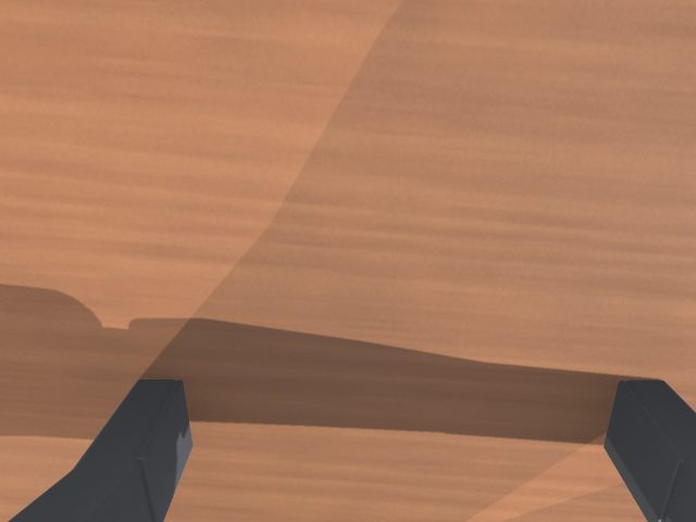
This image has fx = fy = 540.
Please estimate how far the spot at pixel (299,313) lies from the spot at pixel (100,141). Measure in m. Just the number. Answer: 0.052
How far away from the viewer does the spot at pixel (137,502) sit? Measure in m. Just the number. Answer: 0.101
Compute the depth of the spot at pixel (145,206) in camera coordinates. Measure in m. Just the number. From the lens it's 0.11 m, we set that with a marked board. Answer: 0.11
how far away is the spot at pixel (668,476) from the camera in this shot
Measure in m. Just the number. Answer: 0.105
